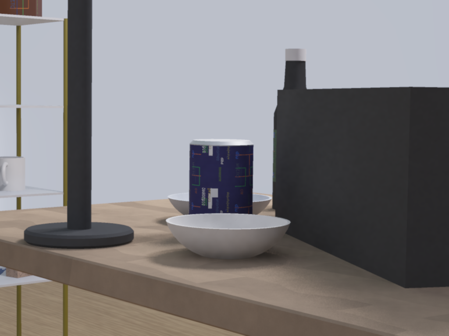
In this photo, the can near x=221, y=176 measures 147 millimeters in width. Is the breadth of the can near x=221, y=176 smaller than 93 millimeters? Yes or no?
no
